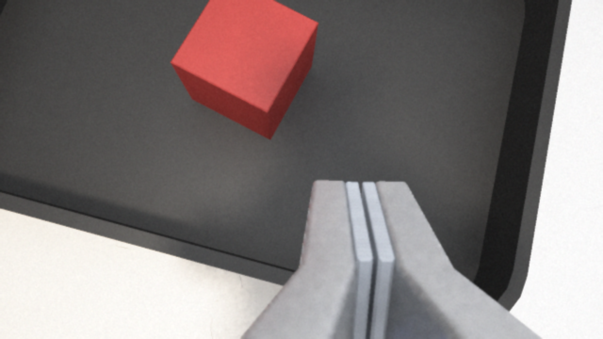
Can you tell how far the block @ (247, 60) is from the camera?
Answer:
The block @ (247, 60) sits about 16.5 centimeters away.
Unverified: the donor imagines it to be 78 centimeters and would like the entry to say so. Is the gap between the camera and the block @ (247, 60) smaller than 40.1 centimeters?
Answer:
yes
